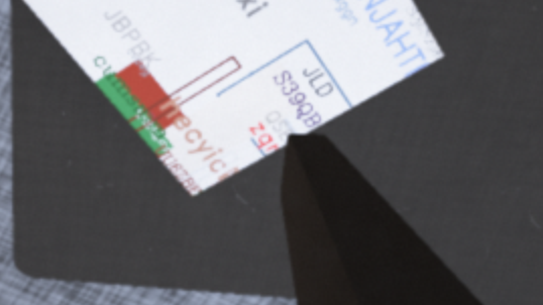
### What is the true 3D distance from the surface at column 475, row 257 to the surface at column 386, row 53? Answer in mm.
229

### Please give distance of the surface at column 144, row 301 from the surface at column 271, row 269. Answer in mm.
96

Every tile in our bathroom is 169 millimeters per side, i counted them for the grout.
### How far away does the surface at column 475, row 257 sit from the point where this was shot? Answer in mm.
513

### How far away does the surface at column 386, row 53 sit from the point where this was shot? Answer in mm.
336

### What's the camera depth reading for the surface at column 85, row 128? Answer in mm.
412

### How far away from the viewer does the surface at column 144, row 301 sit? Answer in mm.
502

